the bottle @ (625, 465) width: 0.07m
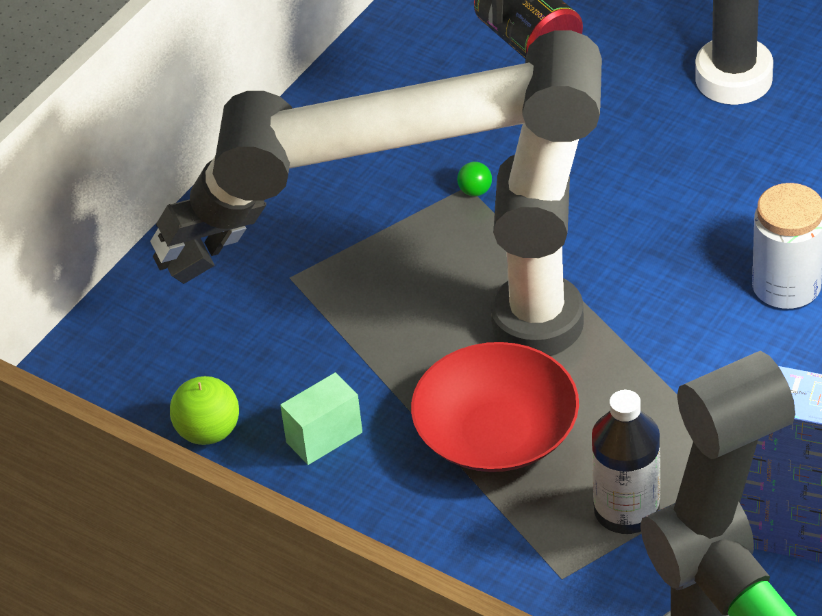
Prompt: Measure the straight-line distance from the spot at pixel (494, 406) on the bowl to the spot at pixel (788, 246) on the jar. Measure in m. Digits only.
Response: 0.38

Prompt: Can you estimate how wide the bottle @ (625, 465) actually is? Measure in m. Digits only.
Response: 0.07

